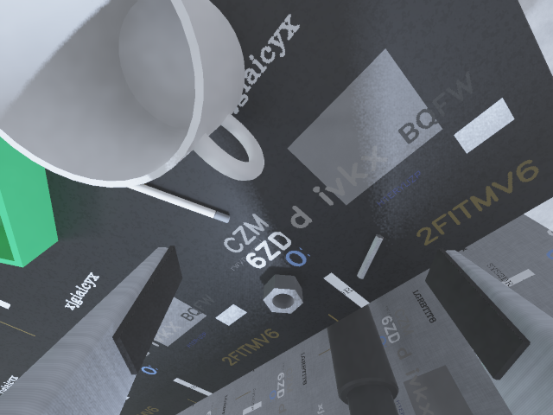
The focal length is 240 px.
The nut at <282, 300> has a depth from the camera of 0.283 m.
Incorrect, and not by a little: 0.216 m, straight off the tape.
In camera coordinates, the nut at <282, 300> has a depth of 0.216 m.
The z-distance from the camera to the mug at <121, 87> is 0.131 m.
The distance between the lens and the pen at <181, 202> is 0.171 m.
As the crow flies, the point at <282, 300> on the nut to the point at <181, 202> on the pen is 0.121 m.
